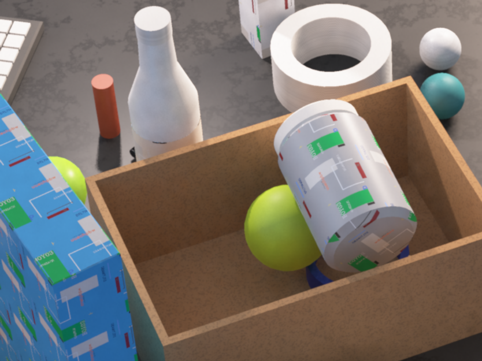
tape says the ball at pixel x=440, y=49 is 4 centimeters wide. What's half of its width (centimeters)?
2
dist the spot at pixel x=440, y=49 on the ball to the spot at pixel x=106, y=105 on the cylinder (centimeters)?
33
